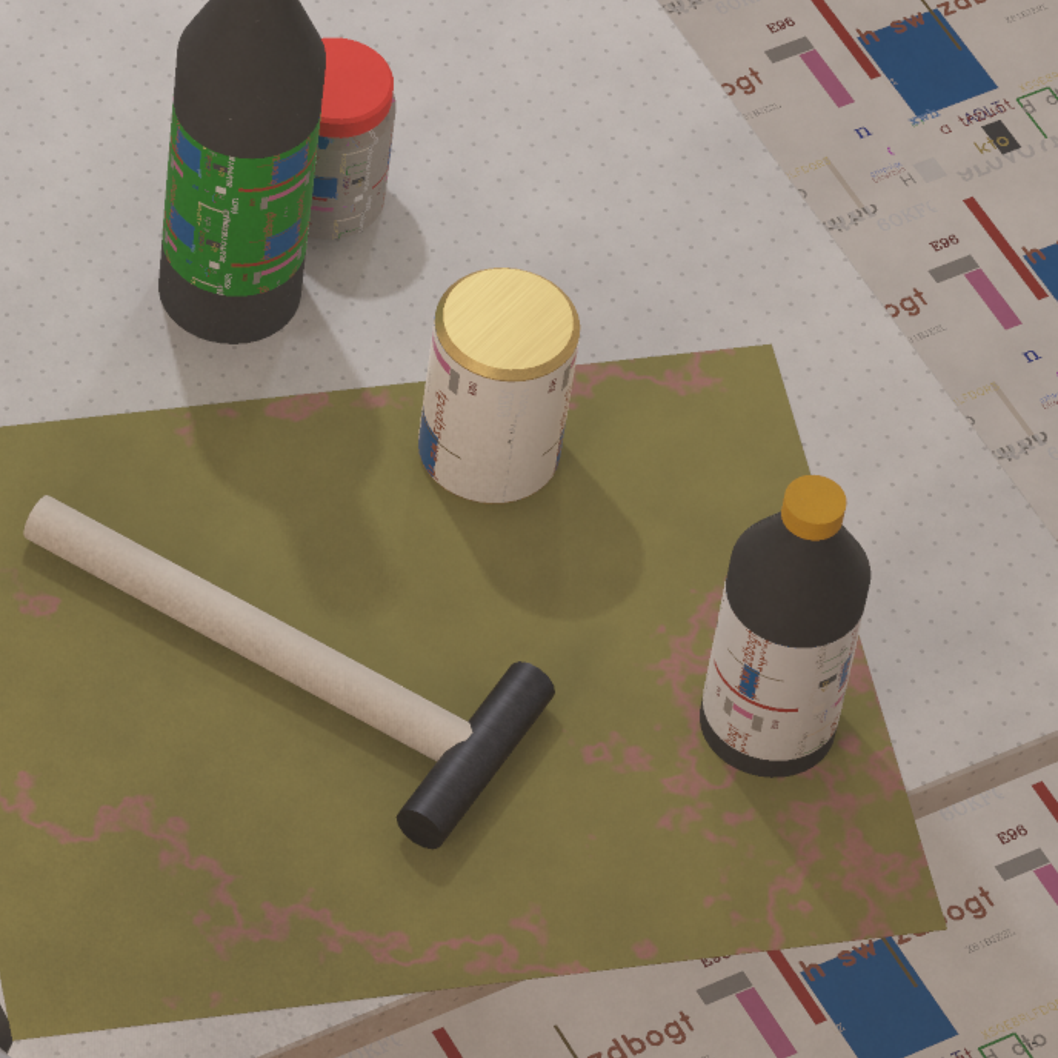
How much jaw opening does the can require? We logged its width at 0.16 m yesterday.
0.16 m
